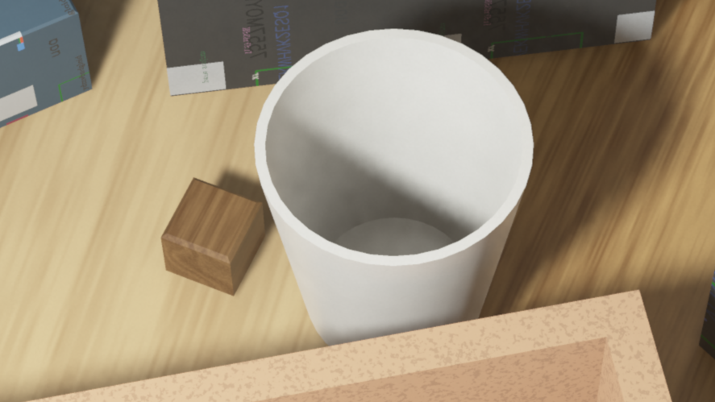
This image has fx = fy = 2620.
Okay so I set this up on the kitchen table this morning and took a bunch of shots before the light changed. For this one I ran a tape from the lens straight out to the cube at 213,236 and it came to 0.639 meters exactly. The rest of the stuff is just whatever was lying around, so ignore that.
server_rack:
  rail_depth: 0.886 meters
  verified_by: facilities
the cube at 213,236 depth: 0.639 meters
